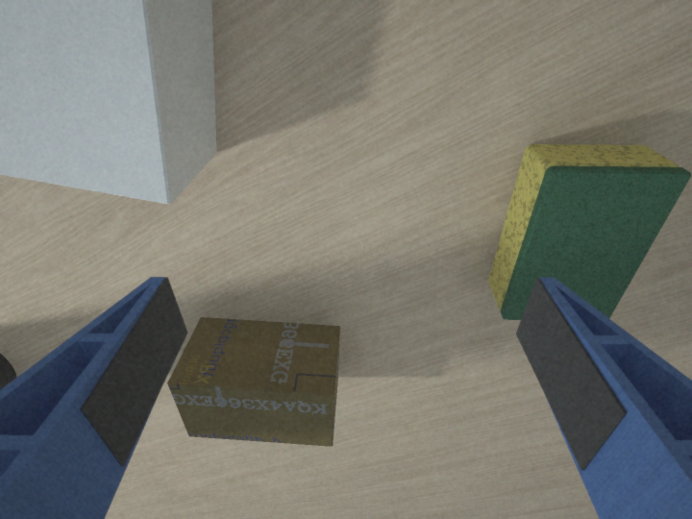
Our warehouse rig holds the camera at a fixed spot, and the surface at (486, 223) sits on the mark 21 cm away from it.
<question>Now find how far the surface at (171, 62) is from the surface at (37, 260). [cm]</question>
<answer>Straight line: 19.3 cm.</answer>
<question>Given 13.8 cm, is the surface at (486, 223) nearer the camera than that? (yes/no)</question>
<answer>no</answer>
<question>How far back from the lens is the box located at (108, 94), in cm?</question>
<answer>12.4 cm from the camera.</answer>
